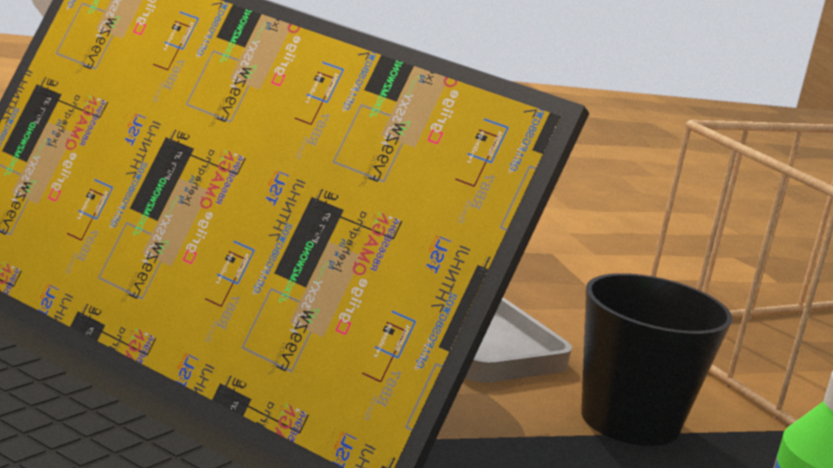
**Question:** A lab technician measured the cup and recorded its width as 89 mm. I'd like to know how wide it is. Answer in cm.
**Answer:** 8.9 cm.

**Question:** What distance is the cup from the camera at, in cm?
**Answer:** ~88.6 cm.

